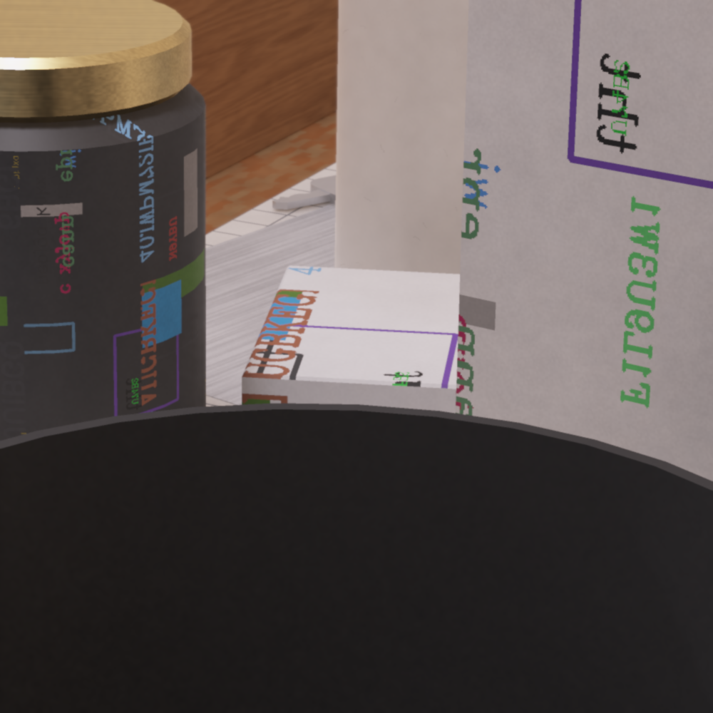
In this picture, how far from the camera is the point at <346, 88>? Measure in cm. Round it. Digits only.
81
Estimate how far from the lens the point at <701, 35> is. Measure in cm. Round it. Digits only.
55
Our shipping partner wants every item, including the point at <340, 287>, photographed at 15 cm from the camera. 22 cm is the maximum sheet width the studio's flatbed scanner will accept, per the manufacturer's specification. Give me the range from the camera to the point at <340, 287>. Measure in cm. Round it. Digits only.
75
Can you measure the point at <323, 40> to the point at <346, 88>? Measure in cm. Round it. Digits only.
254
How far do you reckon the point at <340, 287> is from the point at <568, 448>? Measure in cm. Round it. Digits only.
28
